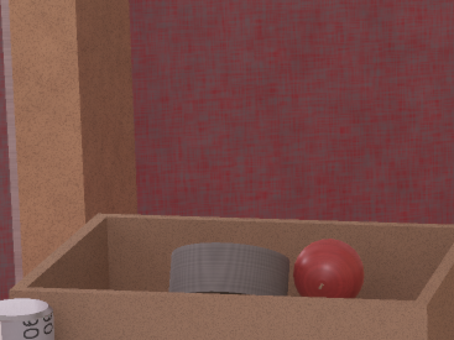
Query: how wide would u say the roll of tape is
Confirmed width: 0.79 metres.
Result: I think there's been a mix-up: it looks like 0.05 metres, not 0.79 metres.
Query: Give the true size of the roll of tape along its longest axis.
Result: Somewhere around 0.11 metres.
